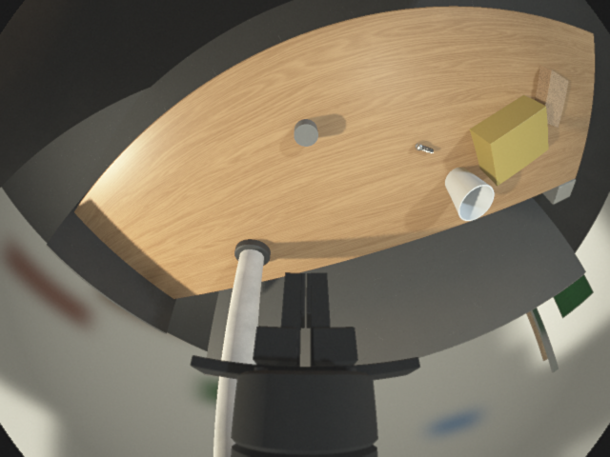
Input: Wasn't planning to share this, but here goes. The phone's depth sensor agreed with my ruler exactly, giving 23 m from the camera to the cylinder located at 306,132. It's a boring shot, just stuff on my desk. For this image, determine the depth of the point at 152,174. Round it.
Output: approx. 0.38 m
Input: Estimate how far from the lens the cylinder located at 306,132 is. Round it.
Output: That 23 m doesn't fit this picture. I'd estimate 0.32 m.
